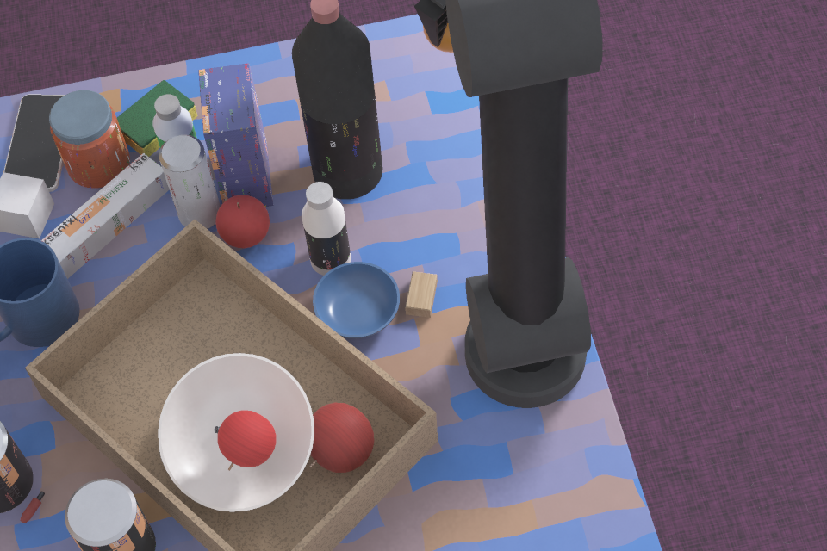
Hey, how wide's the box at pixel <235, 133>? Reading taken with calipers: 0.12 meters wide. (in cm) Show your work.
True span ≈ 12.0 cm (given)
Answer: 12.0 cm
